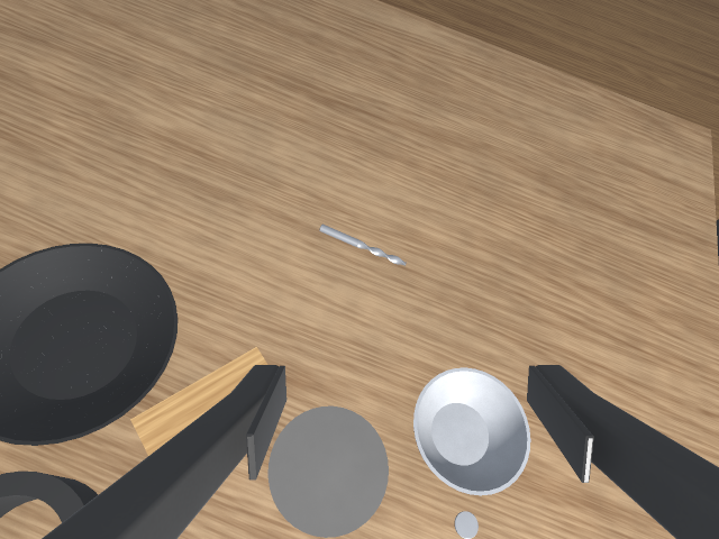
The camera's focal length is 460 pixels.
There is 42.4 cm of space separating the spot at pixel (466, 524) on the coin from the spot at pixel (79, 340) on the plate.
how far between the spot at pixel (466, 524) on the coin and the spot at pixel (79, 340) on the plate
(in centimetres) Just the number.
42.4
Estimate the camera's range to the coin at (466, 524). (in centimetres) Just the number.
44.4
